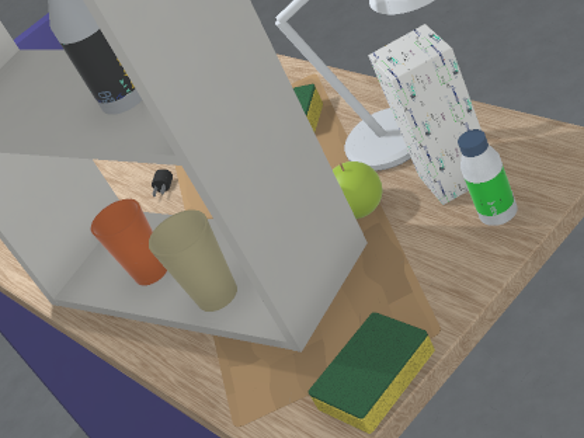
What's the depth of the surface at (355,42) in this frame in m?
3.147
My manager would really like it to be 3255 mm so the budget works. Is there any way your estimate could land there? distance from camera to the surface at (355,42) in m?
3.147
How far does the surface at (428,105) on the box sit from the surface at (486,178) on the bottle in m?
0.101
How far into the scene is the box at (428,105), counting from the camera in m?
1.148
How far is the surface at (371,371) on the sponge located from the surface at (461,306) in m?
0.128
